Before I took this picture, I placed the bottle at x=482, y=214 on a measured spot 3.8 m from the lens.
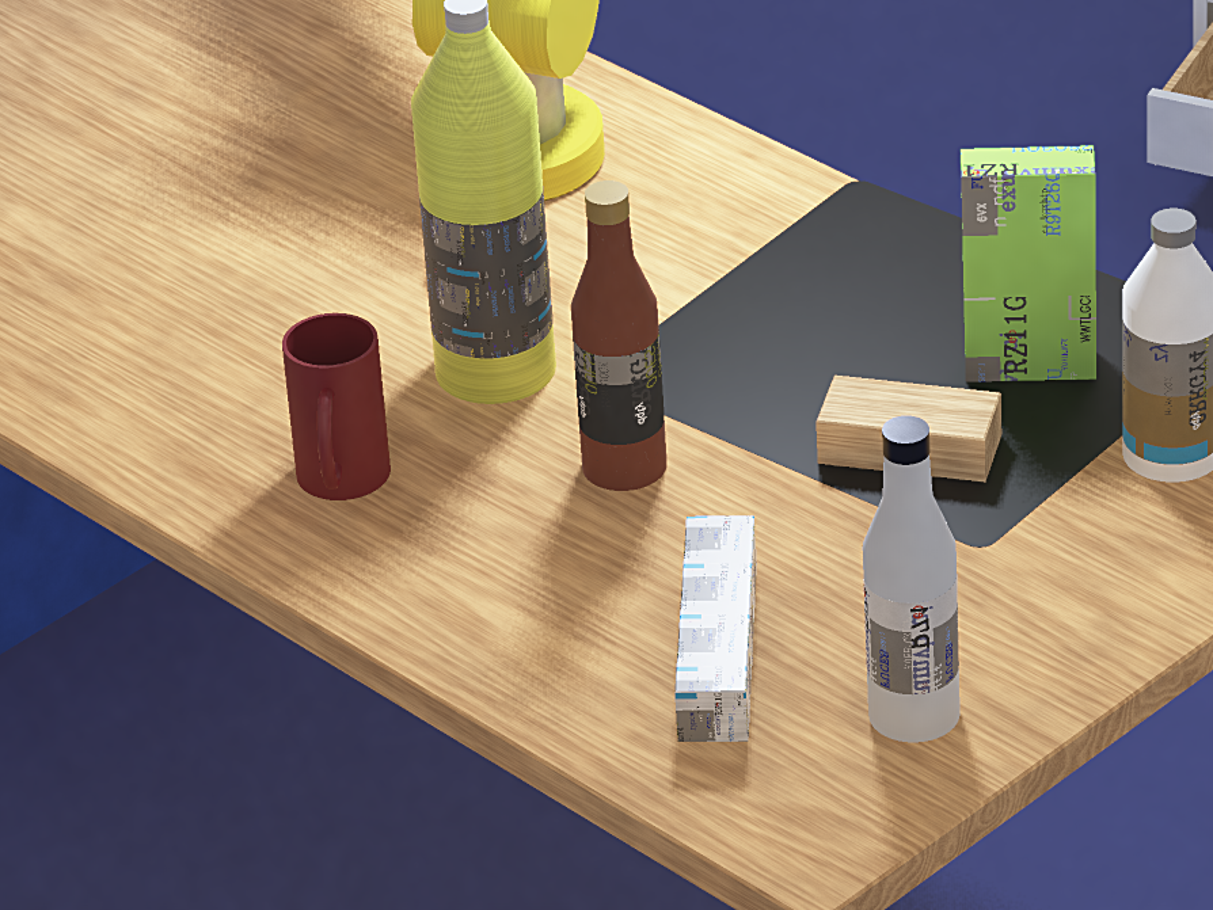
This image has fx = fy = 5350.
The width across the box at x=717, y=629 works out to 0.05 m.
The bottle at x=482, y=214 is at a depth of 3.8 m.
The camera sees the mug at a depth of 3.76 m.
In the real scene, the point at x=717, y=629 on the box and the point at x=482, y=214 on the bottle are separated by 0.39 m, point to point.
